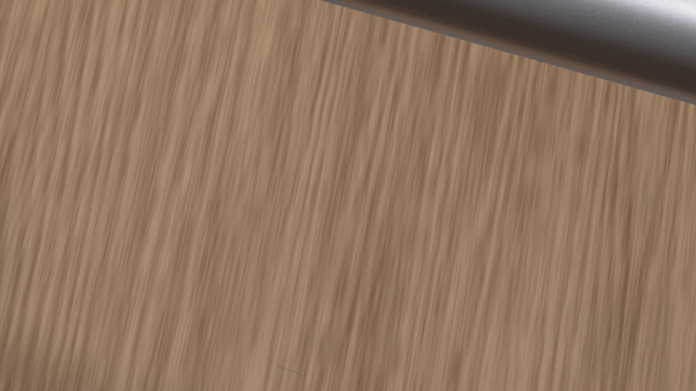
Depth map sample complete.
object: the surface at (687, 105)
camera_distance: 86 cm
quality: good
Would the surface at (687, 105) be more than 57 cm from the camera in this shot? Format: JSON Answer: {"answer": true}
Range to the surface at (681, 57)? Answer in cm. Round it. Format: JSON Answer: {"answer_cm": 56}
